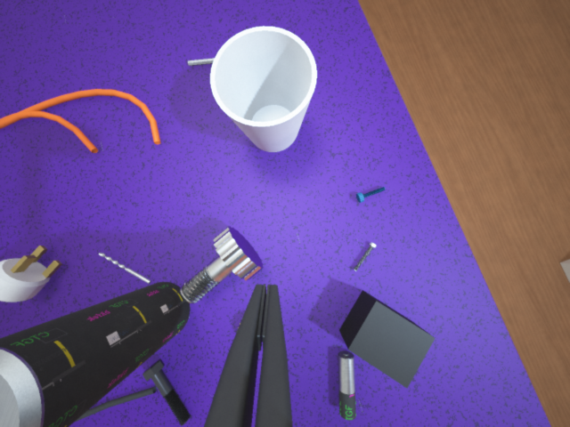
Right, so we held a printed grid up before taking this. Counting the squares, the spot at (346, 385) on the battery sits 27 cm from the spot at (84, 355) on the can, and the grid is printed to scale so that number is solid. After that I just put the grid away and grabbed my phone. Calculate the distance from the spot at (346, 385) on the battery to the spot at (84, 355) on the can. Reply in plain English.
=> Straight line: 27 cm.
